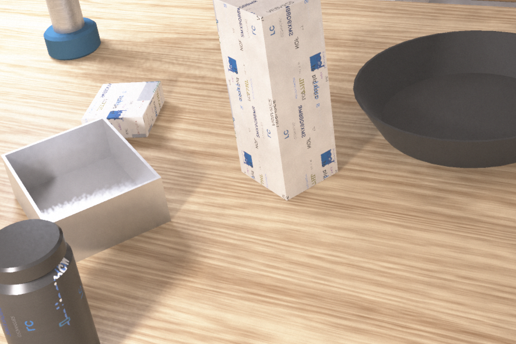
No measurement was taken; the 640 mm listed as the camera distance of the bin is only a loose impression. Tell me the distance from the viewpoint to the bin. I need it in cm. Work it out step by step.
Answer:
Actual size ≈ 12.4 cm
Endpoints: (26, 214), (146, 161)
Apparent size = sqrt((146 - 26)^2 + (214 - 161)^2) = 131 px
Focal length ≈ 850 px
Distance from the camera = focal length * actual size / apparent size = 850 * 12.4 / 131 = 80.5 cm
